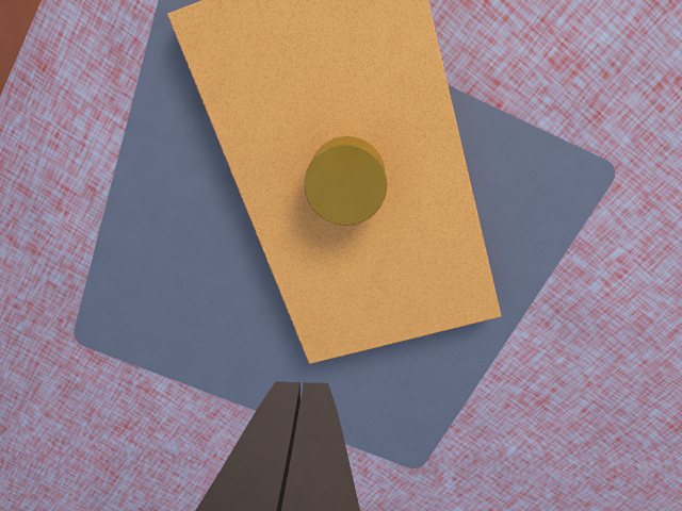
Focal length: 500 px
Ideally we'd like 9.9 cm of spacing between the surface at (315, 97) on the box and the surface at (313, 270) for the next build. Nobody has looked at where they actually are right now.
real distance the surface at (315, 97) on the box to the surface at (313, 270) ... 11.9 cm.
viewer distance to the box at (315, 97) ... 31.1 cm.
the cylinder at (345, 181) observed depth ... 30 cm.
